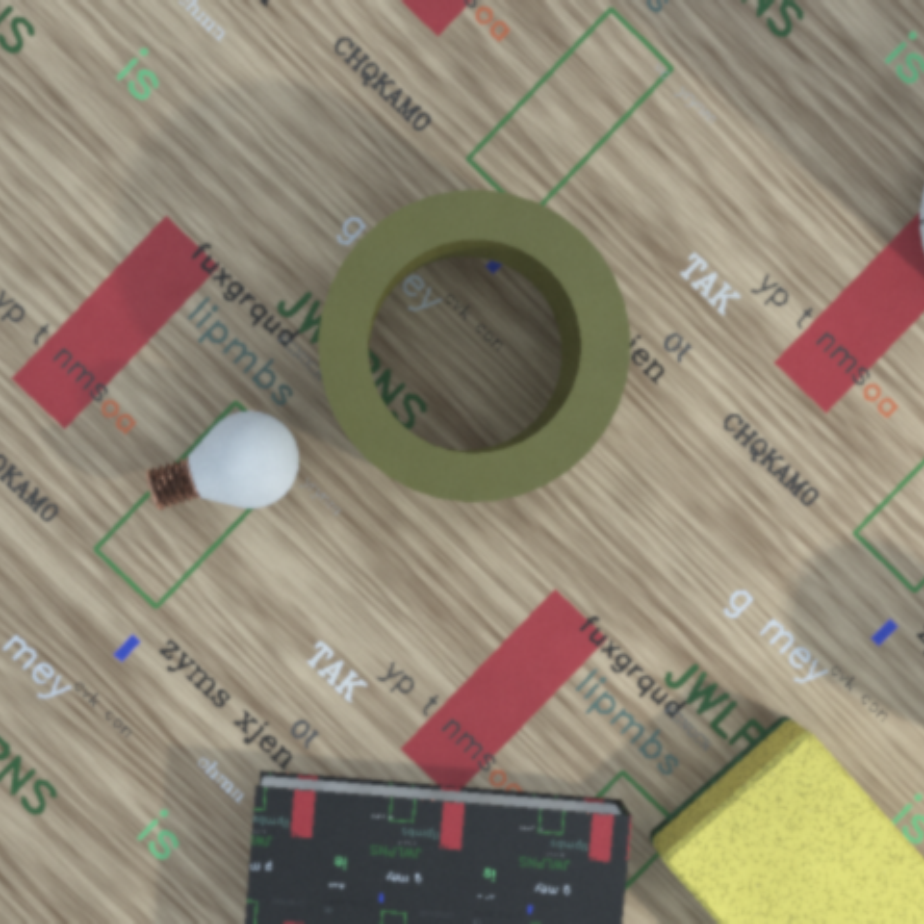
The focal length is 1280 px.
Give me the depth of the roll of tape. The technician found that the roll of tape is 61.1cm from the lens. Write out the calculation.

Depth = 61.1 cm (as stated)
No estimate is needed, so the answer is 61.1 cm.
